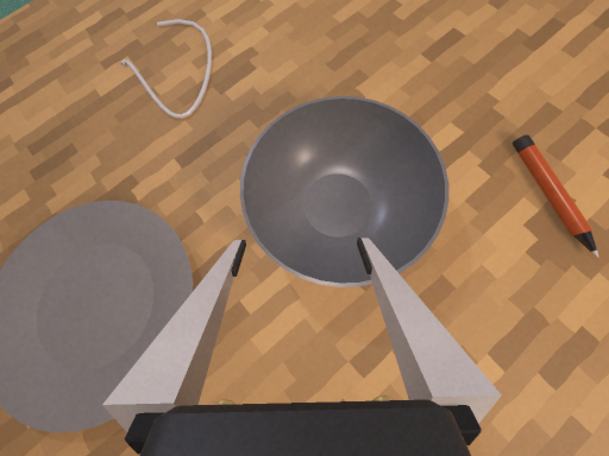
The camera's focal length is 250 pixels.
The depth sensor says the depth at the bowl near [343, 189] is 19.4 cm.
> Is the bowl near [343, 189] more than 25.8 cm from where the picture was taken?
No.
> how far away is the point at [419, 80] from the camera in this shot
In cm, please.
21.9
